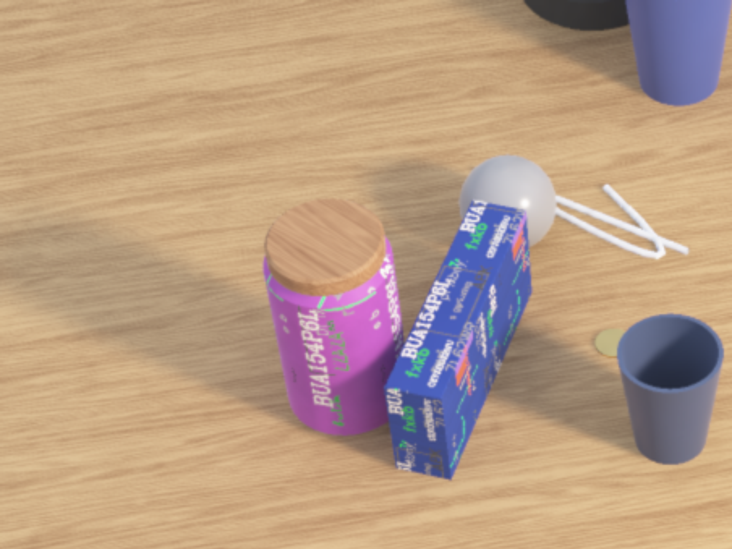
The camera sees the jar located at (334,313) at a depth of 1.38 meters.
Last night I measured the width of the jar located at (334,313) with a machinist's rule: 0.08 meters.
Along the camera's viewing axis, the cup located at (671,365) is 1.45 meters out.
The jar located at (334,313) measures 0.08 meters across.
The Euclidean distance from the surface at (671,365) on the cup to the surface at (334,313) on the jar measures 0.22 meters.
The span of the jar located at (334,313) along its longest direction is 0.16 meters.
